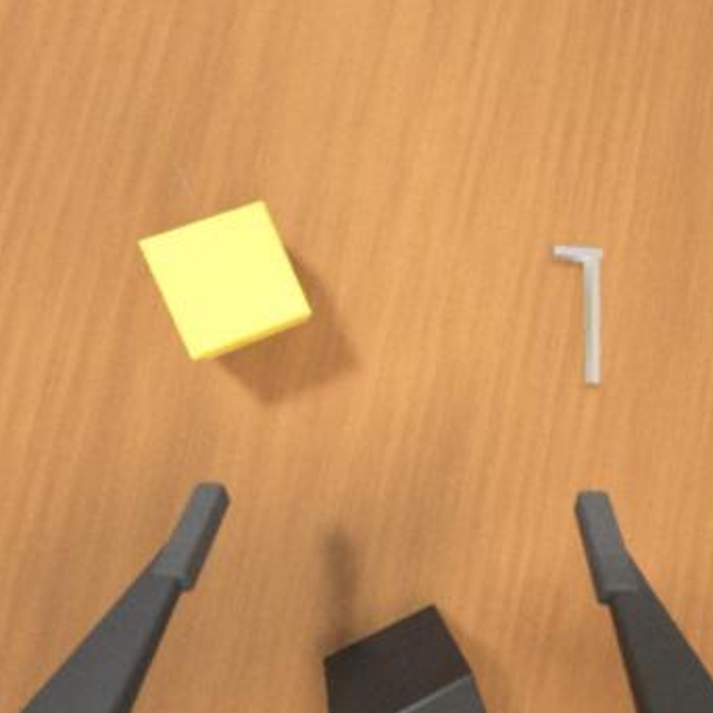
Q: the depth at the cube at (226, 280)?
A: 14.9 centimeters
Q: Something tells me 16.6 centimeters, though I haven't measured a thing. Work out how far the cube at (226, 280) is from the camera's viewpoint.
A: 14.9 centimeters
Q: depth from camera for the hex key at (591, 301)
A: 19.7 centimeters
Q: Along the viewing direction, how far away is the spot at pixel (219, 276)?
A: 14.9 centimeters
